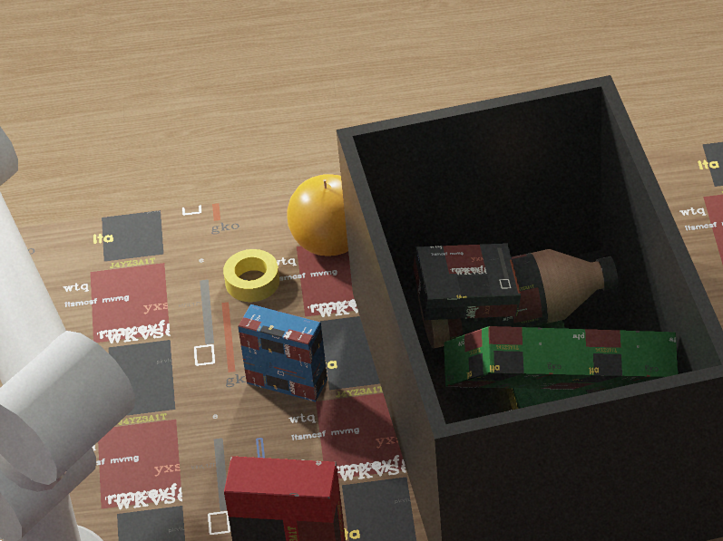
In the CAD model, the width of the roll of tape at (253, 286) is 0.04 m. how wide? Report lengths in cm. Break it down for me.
Physical size ~ 4.0 cm (as stated)
So the width is 4.0 cm.
